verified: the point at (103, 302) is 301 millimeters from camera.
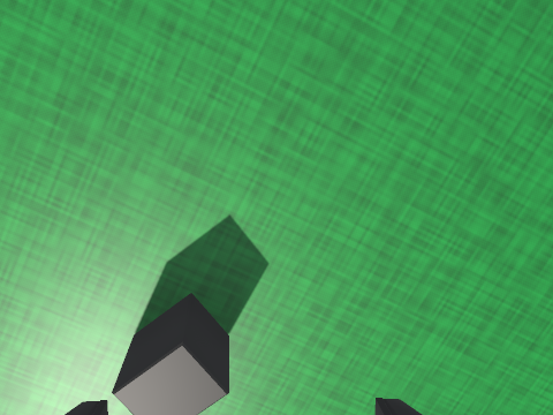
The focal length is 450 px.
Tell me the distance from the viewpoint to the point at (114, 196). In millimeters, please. 284 millimeters
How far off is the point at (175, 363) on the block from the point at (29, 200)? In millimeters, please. 140 millimeters
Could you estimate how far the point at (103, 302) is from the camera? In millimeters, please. 301 millimeters
